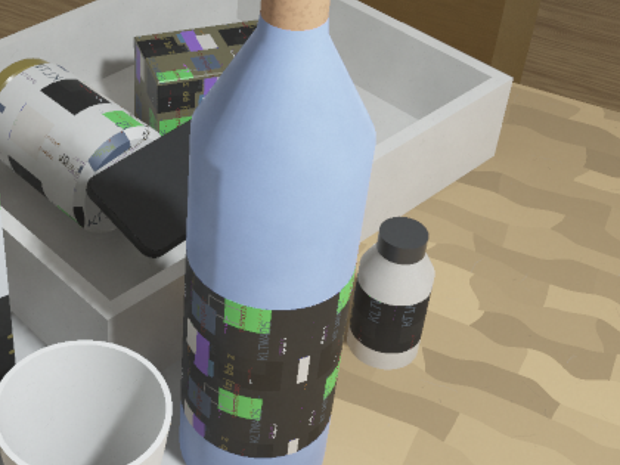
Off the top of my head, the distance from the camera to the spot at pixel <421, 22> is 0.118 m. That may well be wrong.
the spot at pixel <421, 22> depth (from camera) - 1.851 m
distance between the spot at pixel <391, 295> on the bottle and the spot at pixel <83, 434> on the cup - 0.207 m
